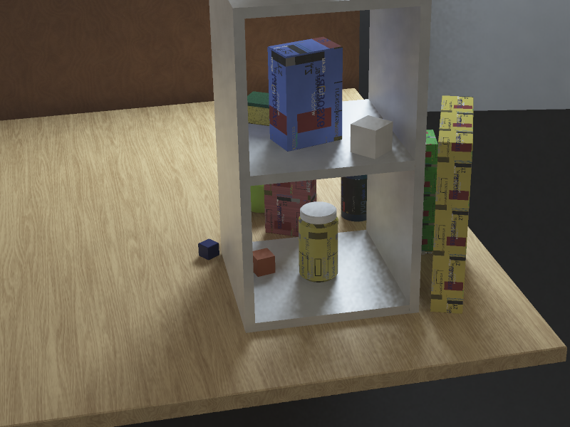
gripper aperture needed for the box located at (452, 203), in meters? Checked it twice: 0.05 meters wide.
The answer is 0.05 meters.
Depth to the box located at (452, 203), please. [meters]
Depth: 1.66 meters.
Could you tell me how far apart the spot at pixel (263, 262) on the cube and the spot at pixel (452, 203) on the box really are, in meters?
I get 0.34 meters.
